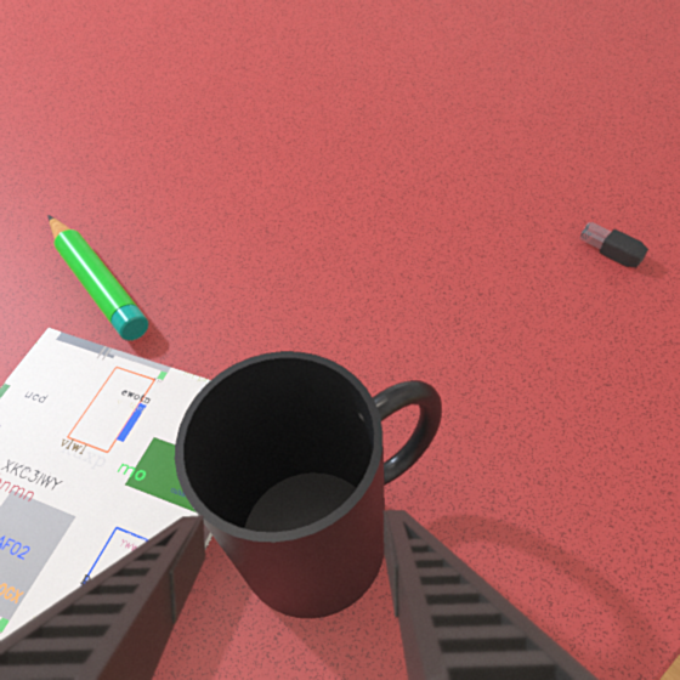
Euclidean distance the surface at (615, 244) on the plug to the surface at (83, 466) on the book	33.2 cm
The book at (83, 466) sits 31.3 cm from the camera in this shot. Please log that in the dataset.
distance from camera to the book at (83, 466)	31.3 cm
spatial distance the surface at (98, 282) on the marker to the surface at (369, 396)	23.9 cm
